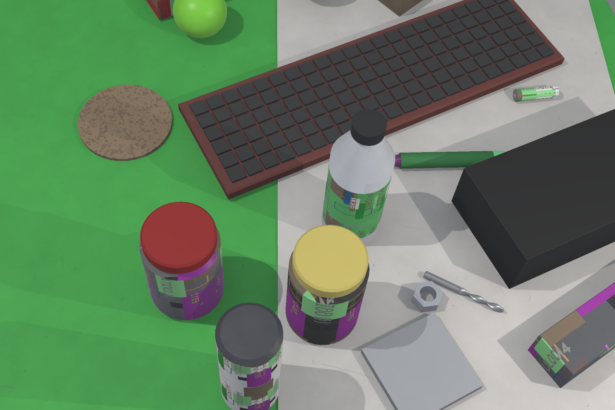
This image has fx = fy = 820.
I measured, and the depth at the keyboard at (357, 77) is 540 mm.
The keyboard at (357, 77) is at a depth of 540 mm.
